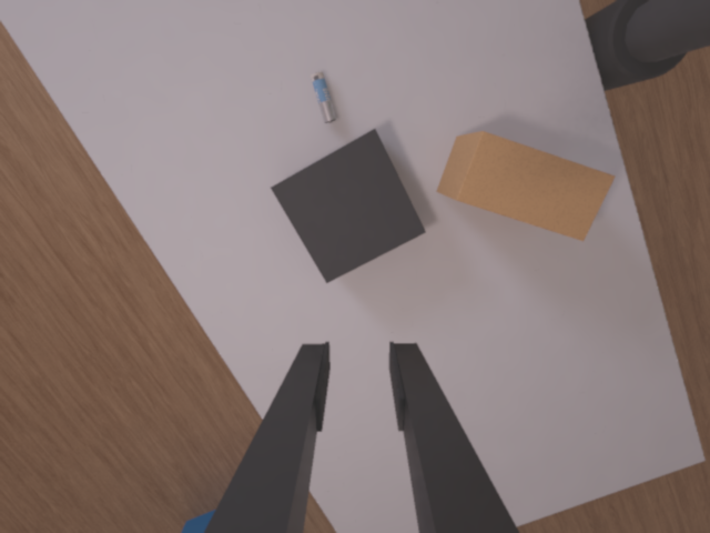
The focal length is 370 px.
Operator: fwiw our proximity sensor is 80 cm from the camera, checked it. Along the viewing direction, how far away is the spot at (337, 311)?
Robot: 49 cm.
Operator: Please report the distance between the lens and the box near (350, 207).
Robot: 40.1 cm.
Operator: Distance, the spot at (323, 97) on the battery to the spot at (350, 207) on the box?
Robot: 12.3 cm.
